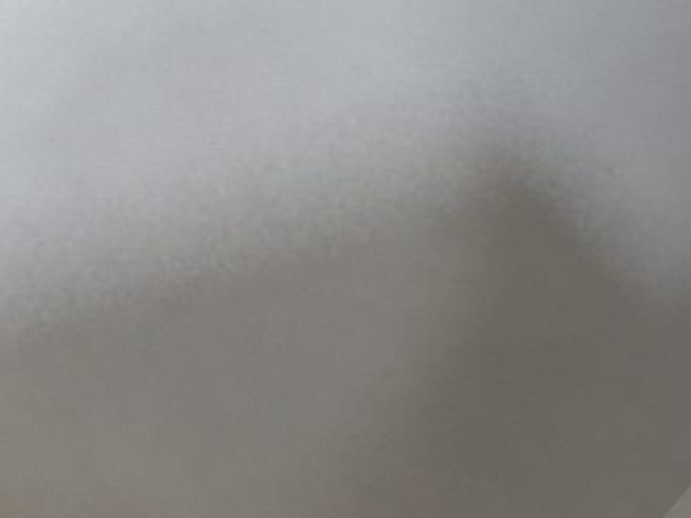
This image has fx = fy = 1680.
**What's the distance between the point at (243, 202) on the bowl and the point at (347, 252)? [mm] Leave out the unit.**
17

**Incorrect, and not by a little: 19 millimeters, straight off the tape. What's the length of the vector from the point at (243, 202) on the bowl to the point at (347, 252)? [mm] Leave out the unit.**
19

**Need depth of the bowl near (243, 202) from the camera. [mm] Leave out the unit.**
275

